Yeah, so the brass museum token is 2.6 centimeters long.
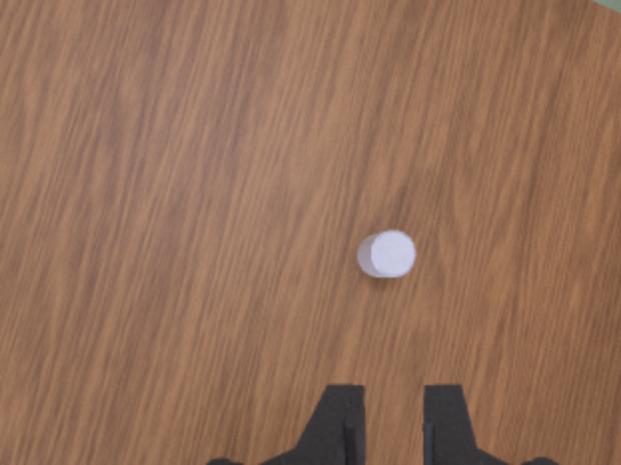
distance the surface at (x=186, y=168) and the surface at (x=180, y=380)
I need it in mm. 90 mm
